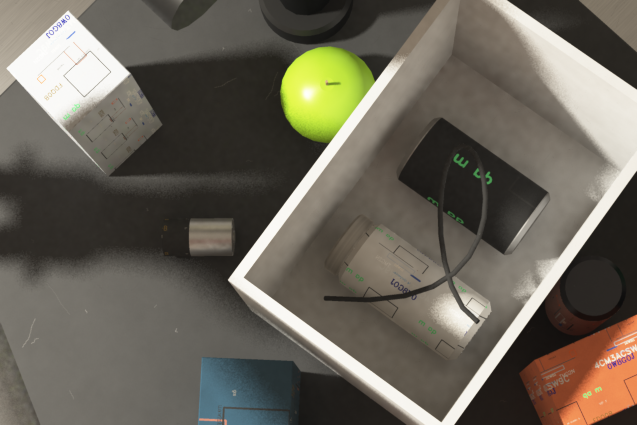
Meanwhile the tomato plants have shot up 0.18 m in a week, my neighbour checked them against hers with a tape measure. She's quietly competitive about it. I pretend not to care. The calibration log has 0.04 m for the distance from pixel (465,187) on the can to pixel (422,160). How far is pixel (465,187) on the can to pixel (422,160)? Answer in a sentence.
Measured in 3D, the distance from pixel (465,187) on the can to pixel (422,160) is 0.04 m.
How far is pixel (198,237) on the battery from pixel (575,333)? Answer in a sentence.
Going straight from pixel (198,237) on the battery to pixel (575,333) covers 0.31 m.
